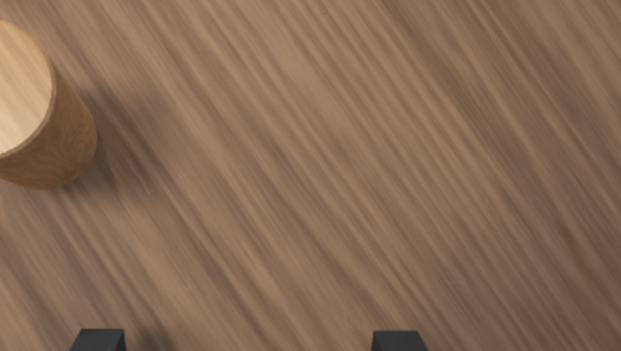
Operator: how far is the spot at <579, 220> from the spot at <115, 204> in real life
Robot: approximately 19.4 centimetres
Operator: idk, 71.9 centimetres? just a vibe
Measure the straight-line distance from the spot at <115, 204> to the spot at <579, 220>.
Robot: approximately 19.4 centimetres
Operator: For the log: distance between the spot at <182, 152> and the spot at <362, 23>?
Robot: approximately 9.5 centimetres
